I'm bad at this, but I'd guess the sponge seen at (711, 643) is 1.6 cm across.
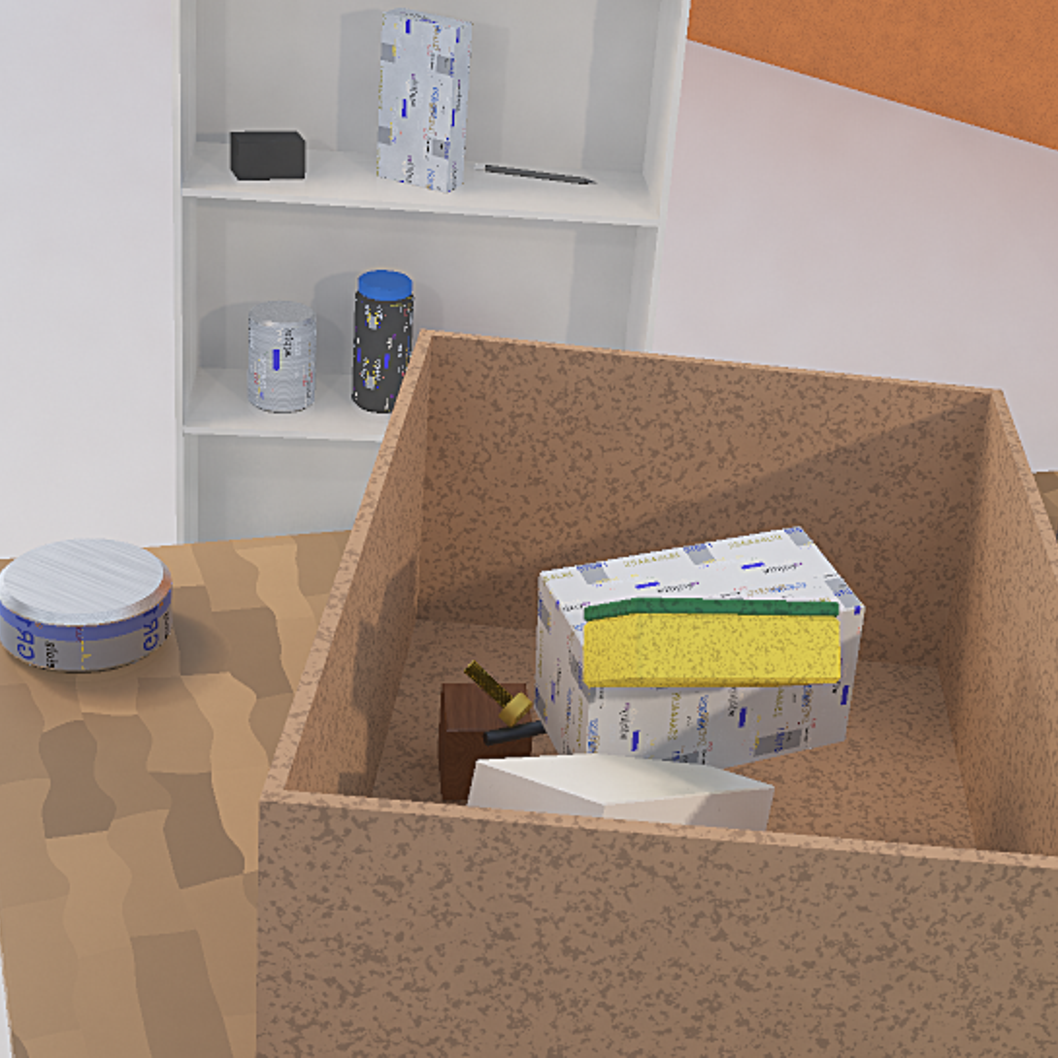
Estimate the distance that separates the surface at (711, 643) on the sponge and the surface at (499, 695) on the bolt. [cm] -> 17.7
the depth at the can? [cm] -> 94.2
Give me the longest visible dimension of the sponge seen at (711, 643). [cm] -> 10.1
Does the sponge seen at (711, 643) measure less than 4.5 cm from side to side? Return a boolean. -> true
